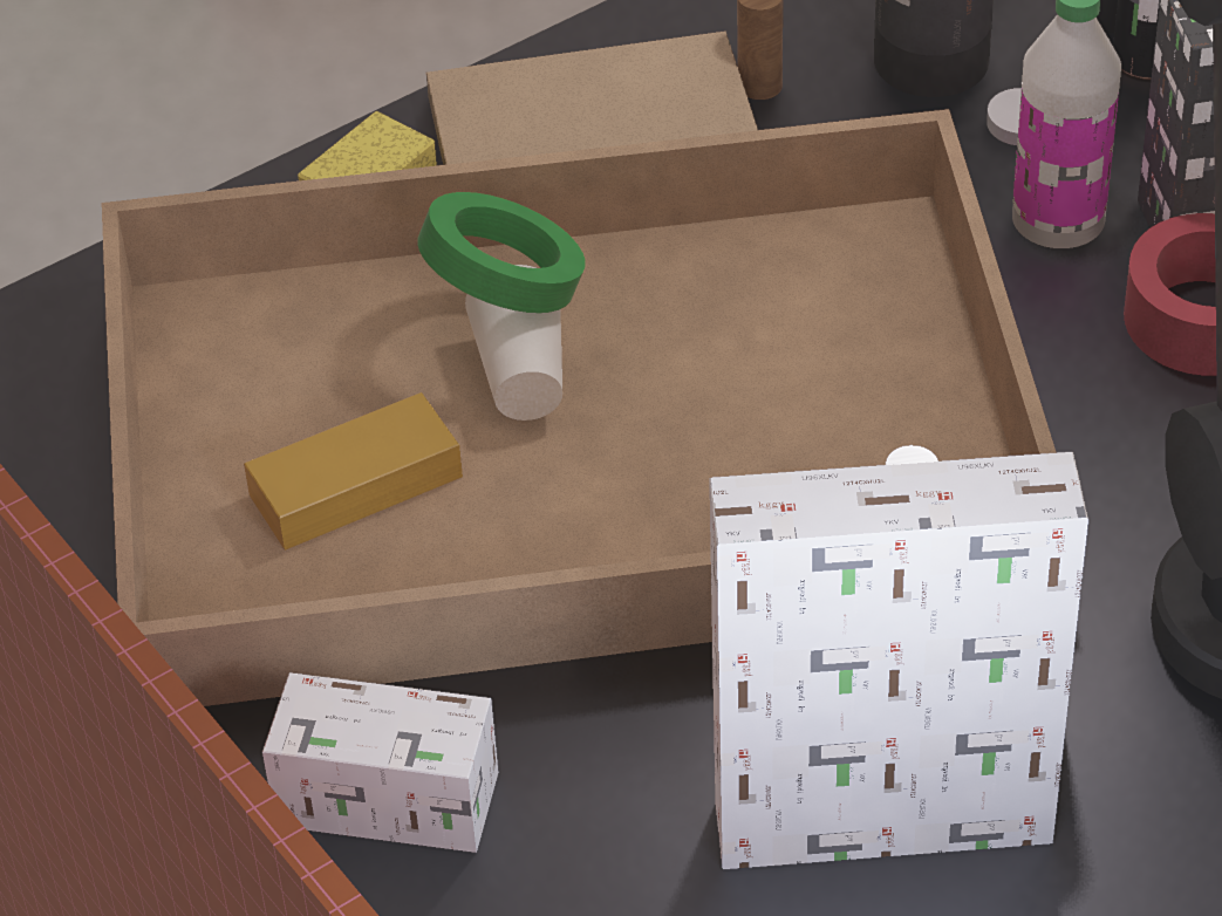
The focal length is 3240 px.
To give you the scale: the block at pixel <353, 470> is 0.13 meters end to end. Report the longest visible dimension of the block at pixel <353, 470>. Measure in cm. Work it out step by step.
Physical size ≈ 13.0 cm (given)
No estimate is needed, so the answer is 13.0 cm.
